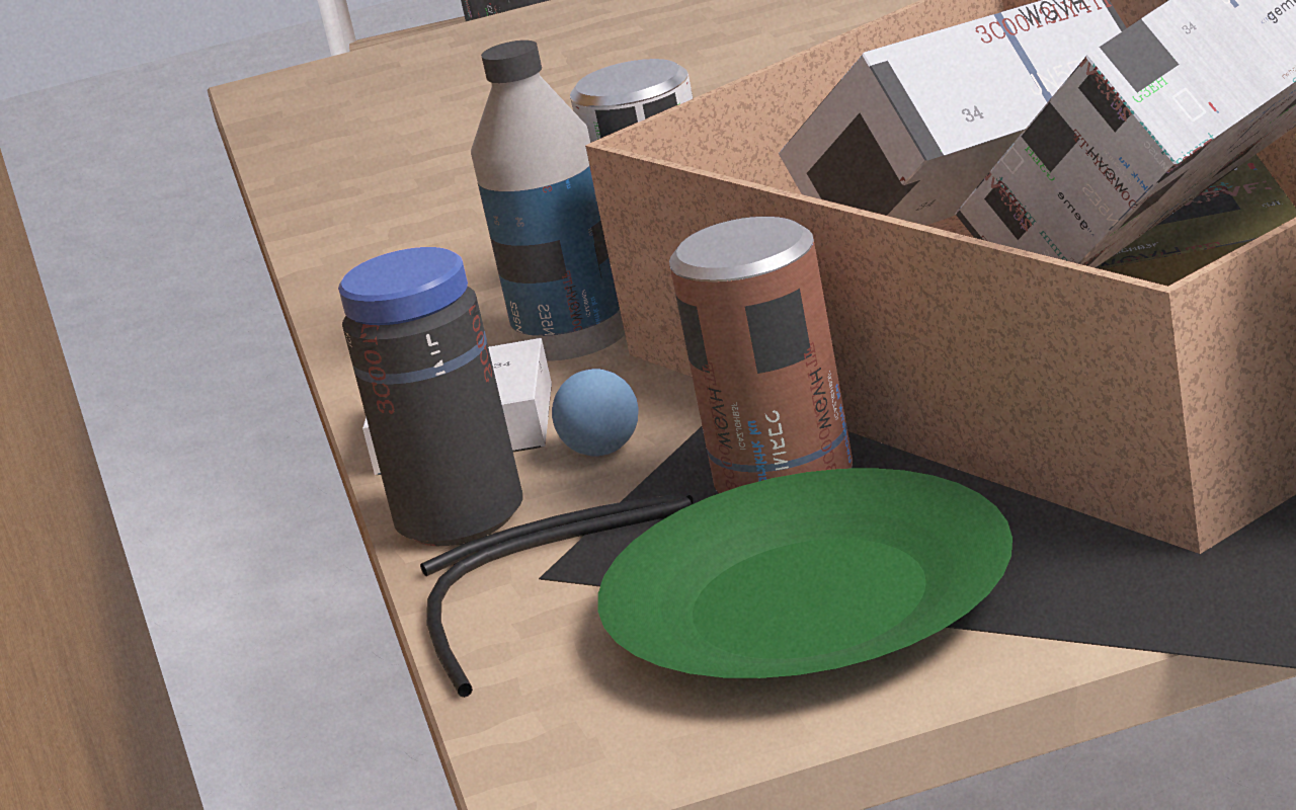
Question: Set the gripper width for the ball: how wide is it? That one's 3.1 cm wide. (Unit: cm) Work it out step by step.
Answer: True size ≈ 3.1 cm (from the question)
No estimate is needed, so the answer is 3.1 cm.
